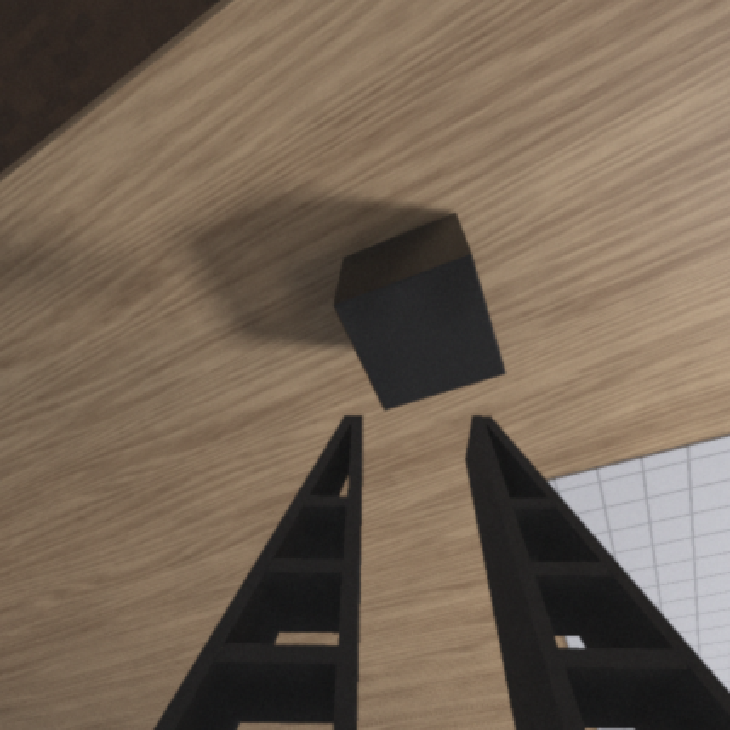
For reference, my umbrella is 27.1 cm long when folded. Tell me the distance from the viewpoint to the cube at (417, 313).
~13.1 cm.
